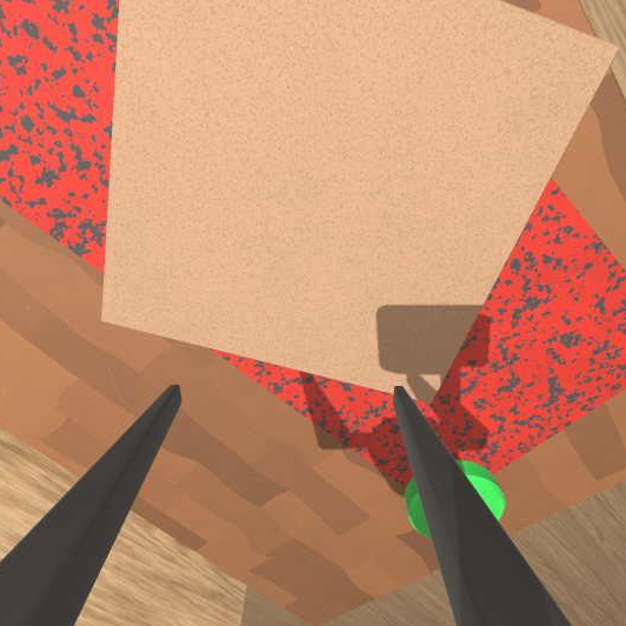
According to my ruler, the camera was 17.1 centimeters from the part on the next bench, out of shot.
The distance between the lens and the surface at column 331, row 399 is 31 centimeters.
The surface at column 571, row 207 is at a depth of 24.3 centimeters.
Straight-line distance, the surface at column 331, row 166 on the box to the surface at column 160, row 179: 8.5 centimeters.
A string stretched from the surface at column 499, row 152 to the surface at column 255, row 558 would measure 44.3 centimeters.
